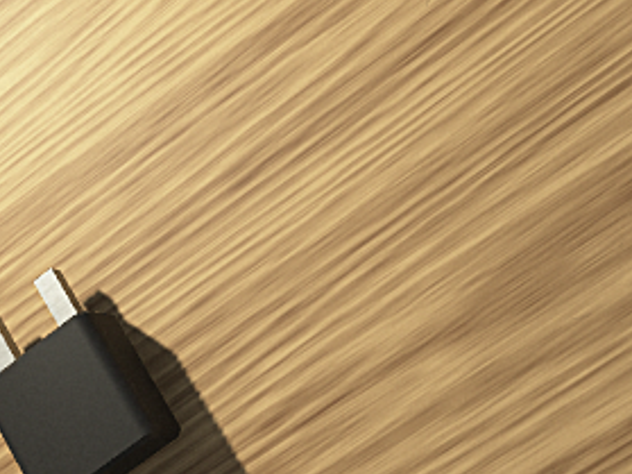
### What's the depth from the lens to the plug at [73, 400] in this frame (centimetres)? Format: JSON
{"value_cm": 24.1}

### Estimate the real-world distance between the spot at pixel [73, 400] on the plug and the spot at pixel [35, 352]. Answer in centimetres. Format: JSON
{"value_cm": 1.7}

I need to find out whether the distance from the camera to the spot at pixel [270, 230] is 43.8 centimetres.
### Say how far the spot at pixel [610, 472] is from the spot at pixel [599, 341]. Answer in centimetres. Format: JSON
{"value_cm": 3.1}

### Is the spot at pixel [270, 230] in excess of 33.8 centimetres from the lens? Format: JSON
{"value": false}

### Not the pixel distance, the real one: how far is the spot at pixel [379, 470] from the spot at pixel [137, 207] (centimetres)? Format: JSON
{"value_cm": 9.8}

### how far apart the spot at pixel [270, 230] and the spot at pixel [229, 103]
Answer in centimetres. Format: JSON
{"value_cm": 3.6}

